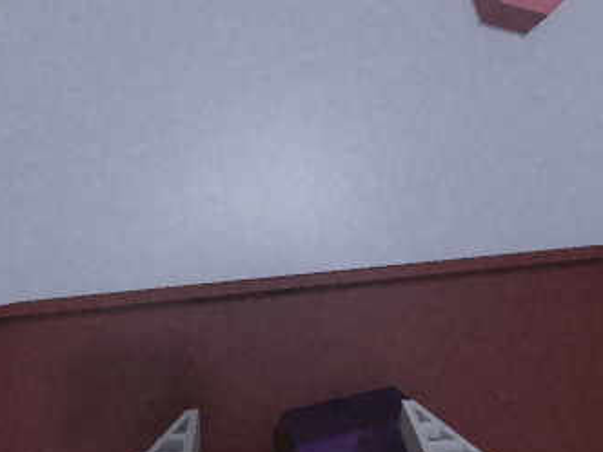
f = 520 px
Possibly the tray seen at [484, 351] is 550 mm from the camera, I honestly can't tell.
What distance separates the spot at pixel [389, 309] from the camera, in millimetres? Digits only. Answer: 231
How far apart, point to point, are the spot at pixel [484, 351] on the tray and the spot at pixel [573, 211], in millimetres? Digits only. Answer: 77
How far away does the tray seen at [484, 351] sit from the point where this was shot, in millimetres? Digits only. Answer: 234
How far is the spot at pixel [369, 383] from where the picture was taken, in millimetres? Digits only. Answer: 228
